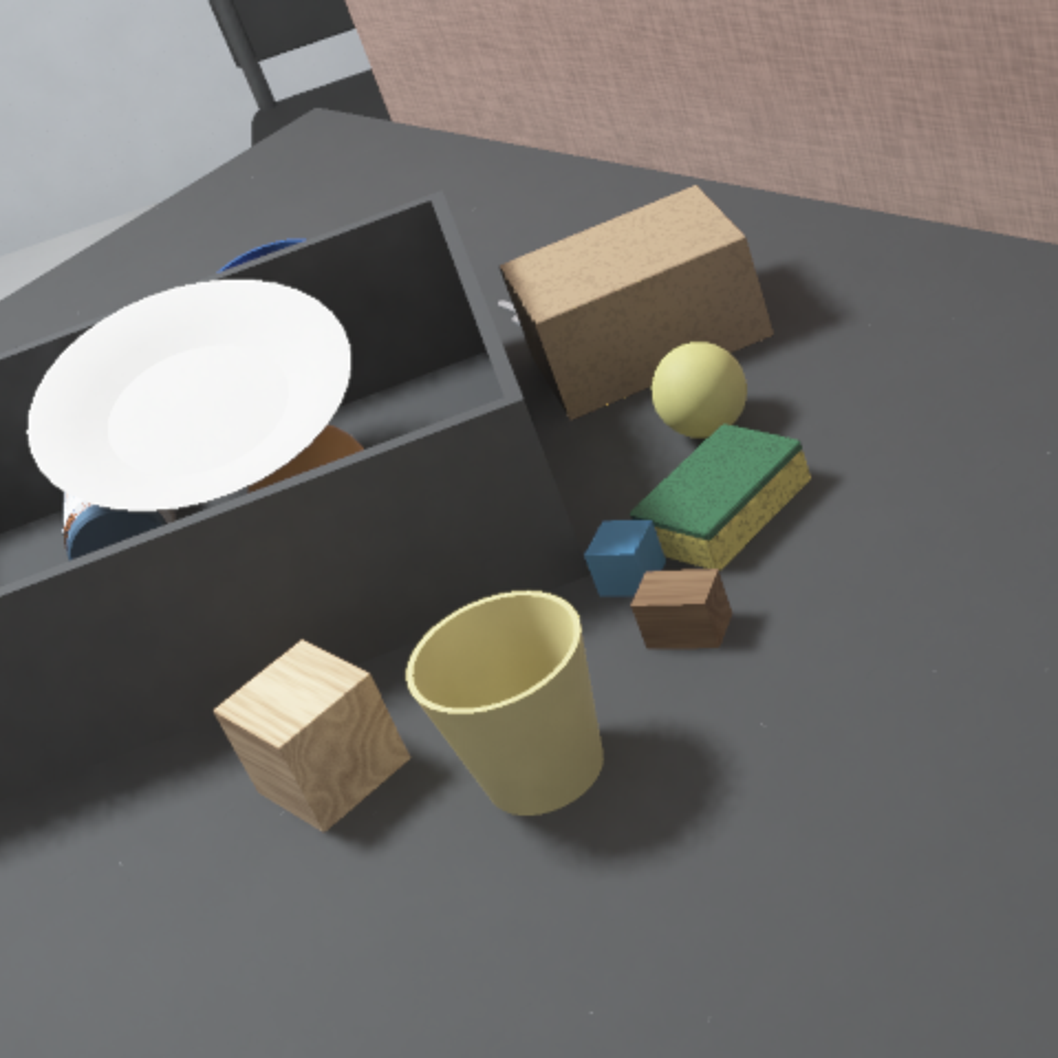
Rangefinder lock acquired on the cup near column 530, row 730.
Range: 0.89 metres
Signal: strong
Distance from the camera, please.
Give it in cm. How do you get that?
Depth ≈ 89.0 cm (your figure)
No estimate is needed, so the answer is 89.0 cm.
